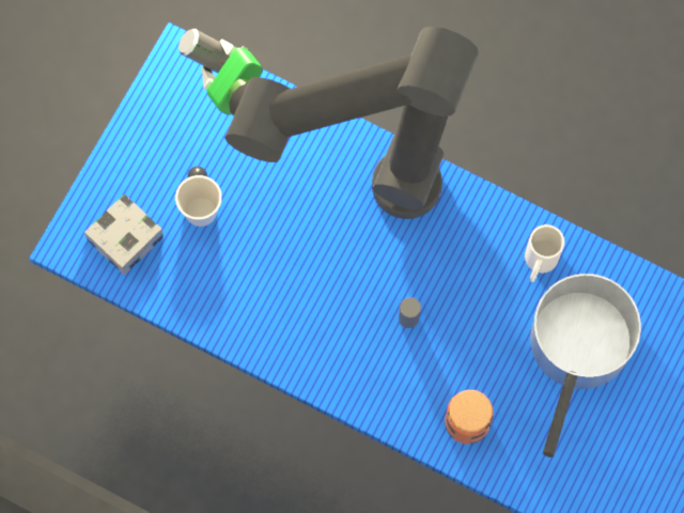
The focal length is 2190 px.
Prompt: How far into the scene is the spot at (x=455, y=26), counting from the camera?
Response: 5.27 m

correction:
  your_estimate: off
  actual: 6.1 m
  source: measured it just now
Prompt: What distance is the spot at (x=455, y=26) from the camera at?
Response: 6.1 m

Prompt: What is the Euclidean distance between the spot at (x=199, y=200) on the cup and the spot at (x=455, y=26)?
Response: 1.38 m

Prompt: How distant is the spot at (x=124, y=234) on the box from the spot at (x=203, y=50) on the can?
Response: 0.51 m

